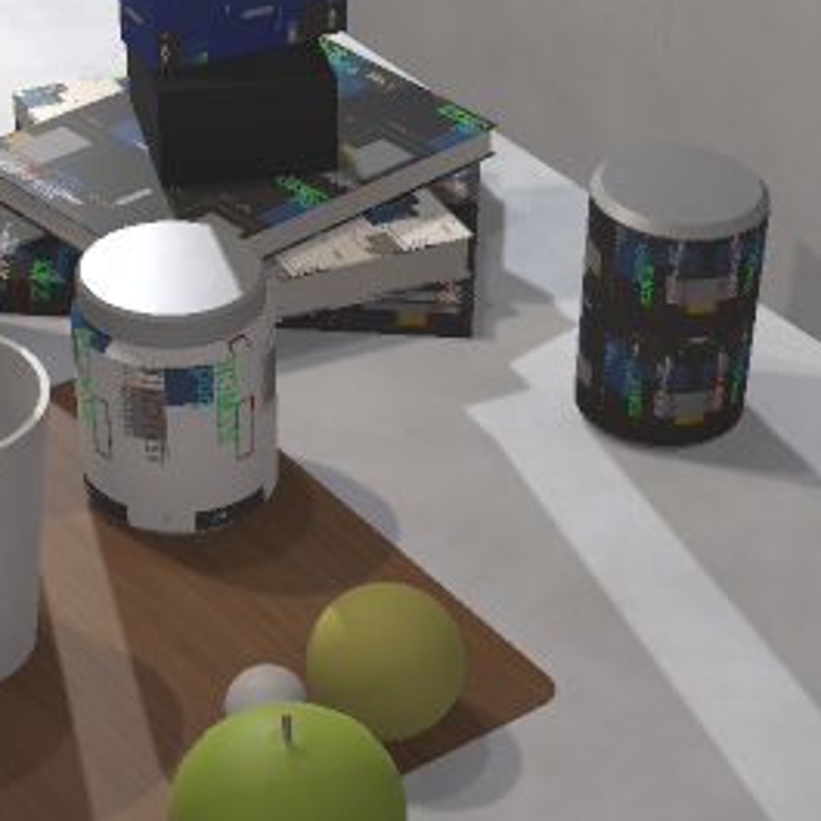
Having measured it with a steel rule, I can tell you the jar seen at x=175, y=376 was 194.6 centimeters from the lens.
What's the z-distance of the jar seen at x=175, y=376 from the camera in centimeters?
194.6 centimeters
